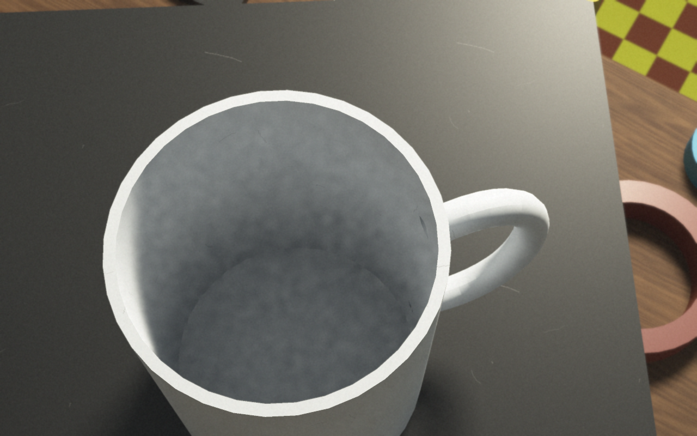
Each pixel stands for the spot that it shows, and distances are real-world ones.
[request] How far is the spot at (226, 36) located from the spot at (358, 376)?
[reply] 5.6 inches
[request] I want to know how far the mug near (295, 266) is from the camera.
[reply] 15.1 inches
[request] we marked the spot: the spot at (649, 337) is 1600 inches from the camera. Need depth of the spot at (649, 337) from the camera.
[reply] 1600 inches can't be right. It looks like about 24.1 inches.
